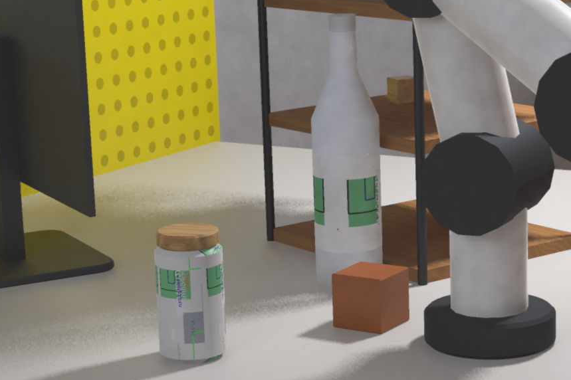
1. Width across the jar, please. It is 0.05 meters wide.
The width across the jar works out to 0.05 meters.
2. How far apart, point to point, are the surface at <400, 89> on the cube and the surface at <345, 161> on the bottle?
The distance from the surface at <400, 89> on the cube to the surface at <345, 161> on the bottle is 0.22 meters.
